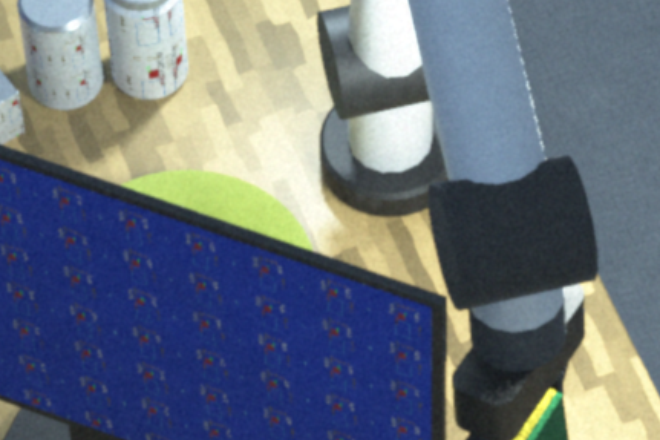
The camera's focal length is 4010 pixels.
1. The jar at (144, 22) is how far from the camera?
11.2 ft
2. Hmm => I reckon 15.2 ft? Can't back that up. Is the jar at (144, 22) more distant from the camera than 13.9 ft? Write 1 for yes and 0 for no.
0
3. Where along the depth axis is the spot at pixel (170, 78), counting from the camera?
11.5 ft
